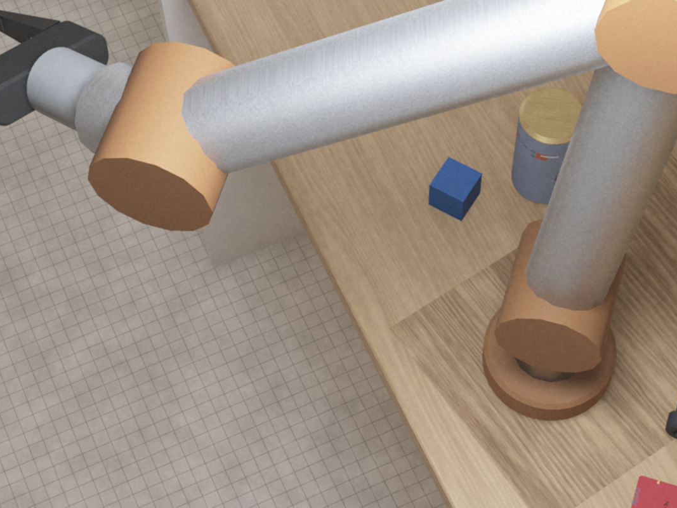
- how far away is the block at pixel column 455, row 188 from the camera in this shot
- 1652 millimetres
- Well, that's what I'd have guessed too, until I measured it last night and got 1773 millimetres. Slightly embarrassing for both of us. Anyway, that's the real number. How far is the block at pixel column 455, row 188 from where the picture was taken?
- 1773 millimetres
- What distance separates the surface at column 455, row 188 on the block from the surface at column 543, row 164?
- 101 millimetres
